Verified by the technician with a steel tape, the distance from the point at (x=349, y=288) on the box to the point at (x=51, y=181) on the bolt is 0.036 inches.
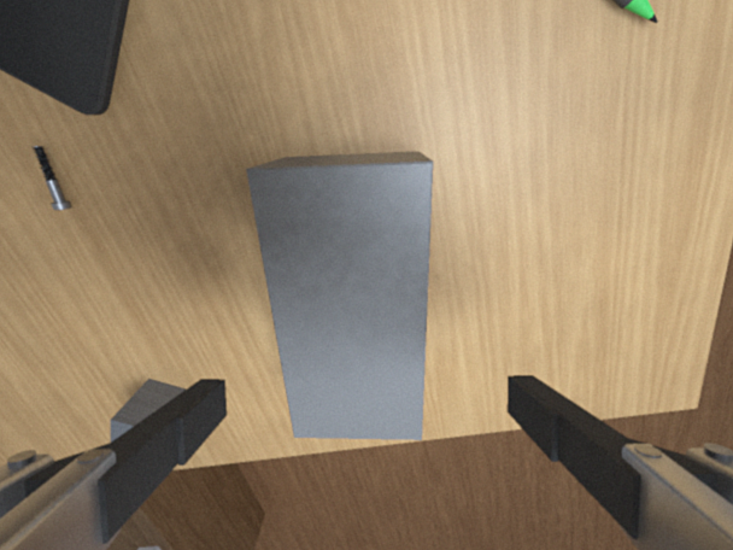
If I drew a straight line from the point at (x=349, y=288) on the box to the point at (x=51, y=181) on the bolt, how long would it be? I think there's been a mix-up: it looks like 7.6 inches, not 0.036 inches.
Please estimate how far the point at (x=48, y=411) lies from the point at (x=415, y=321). around 13.3 inches
